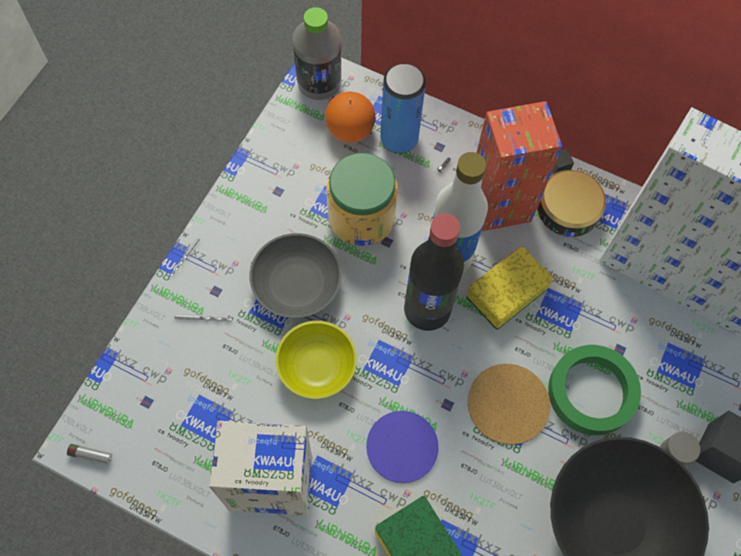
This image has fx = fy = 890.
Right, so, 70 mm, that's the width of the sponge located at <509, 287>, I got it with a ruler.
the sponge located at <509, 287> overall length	106 mm
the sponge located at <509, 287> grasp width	70 mm
